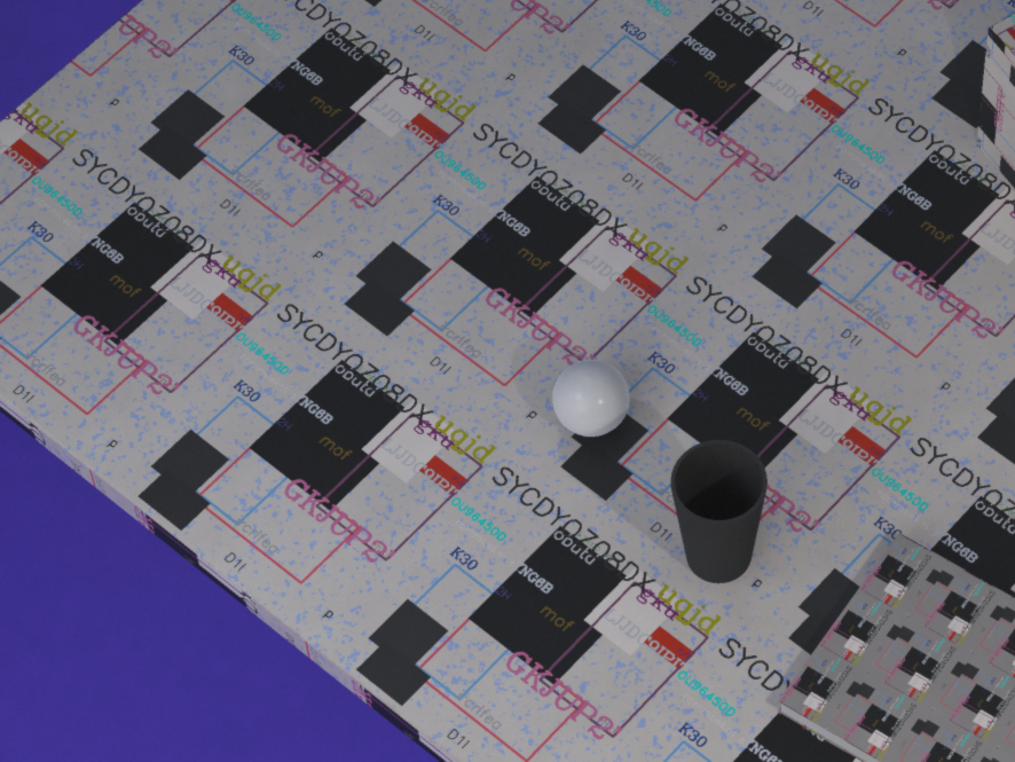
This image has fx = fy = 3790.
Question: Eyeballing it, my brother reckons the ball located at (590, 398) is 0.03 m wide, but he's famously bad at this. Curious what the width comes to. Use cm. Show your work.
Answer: Distance from the camera ≈ 277.7 cm
Endpoints: (552, 398), (629, 398)
Apparent span = 629 - 552 = 77 px
Real span = distance from the camera · apparent span / focal length = 277.7 · 77 / 3790 = 5.6 cm
